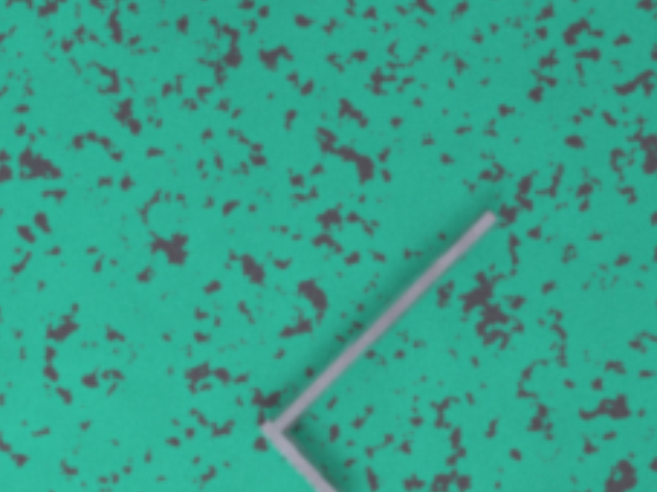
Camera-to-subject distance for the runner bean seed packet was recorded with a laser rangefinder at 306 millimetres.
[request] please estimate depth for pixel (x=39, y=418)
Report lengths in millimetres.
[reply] 167
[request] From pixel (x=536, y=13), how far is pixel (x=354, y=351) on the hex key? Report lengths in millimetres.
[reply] 70
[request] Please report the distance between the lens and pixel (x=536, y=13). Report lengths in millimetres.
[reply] 161
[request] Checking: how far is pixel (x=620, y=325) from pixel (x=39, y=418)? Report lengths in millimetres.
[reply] 108
